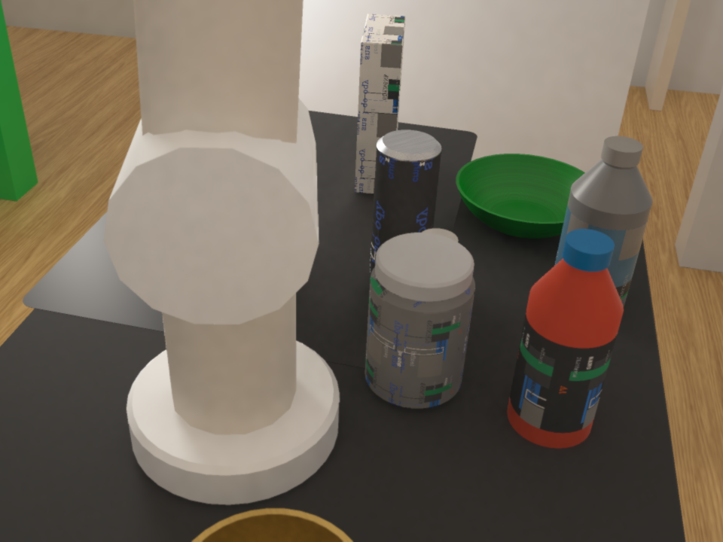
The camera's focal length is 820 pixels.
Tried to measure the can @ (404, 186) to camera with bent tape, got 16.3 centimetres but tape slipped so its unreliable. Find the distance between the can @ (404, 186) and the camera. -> 66.4 centimetres.
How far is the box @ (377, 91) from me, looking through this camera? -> 80.7 centimetres.
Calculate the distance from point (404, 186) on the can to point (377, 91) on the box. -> 18 centimetres.
